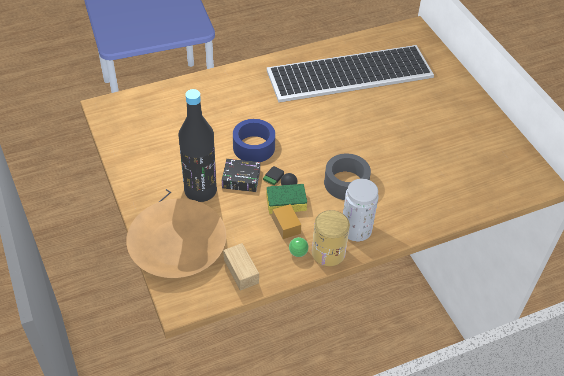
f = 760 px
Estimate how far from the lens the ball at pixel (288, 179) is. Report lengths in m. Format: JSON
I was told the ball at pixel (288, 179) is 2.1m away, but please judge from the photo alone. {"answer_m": 1.77}
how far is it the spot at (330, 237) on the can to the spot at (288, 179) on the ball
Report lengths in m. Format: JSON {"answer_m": 0.24}
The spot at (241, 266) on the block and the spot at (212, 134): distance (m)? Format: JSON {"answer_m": 0.29}
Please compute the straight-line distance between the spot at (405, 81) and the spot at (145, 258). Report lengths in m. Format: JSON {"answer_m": 0.87}
